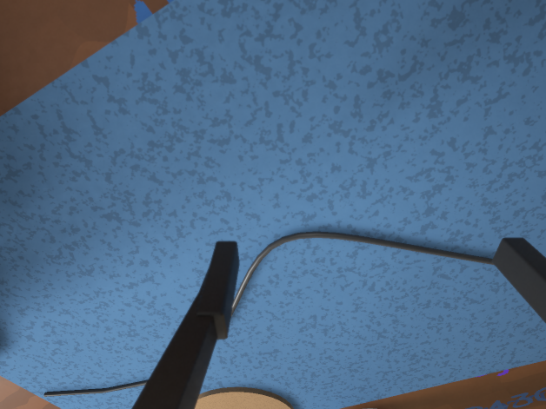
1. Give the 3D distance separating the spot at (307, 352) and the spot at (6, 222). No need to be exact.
21 cm.
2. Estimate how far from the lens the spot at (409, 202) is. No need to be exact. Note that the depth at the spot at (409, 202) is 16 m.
16 m can't be right. It looks like about 16 cm.
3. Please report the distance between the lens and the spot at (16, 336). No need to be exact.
22 cm.
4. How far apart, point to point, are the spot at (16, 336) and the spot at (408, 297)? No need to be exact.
28 cm.
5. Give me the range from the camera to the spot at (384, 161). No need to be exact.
14 cm.
